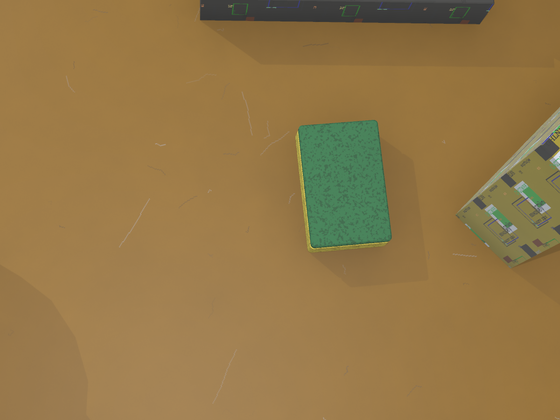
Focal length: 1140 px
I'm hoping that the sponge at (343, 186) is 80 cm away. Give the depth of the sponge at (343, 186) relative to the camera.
82.1 cm
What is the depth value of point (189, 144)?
84.4 cm
